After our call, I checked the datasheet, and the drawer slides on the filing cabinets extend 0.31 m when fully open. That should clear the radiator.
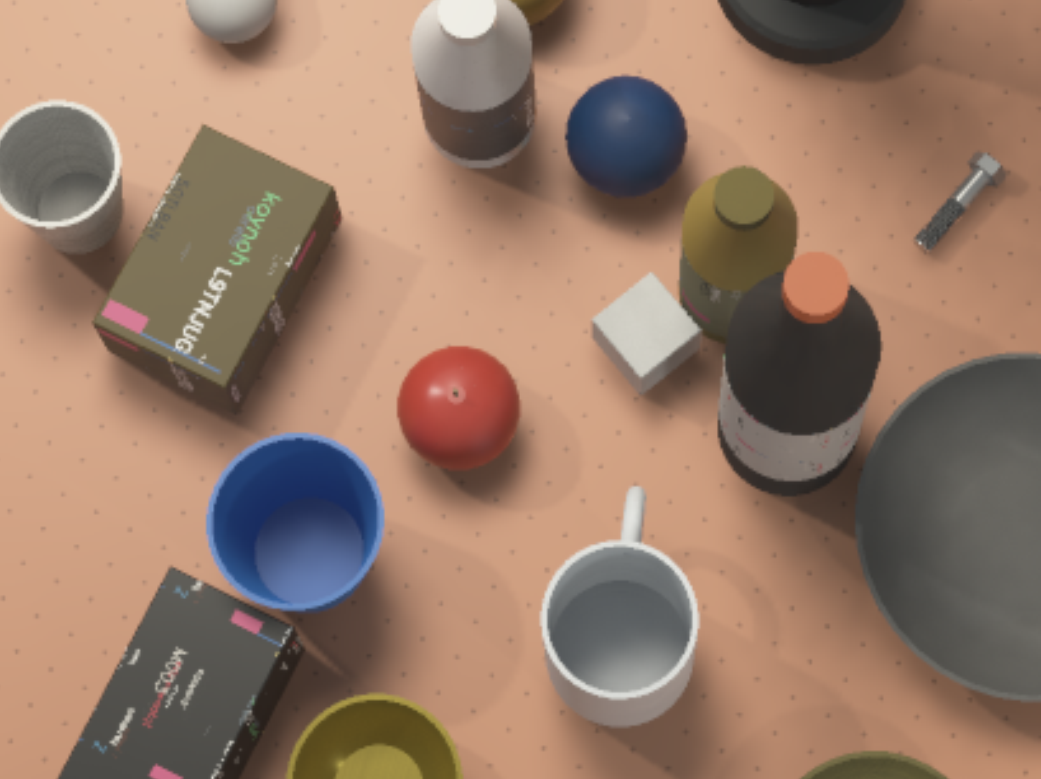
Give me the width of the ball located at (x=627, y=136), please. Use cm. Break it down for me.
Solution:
Distance from the camera ≈ 189.4 cm
Opposite edges: (566, 137), (685, 137)
Size in the image = 685 - 566 = 119 px
Focal length ≈ 3500 px
Real size = distance from the camera · size in the image / focal length = 189.4 · 119 / 3500 = 6.4 cm
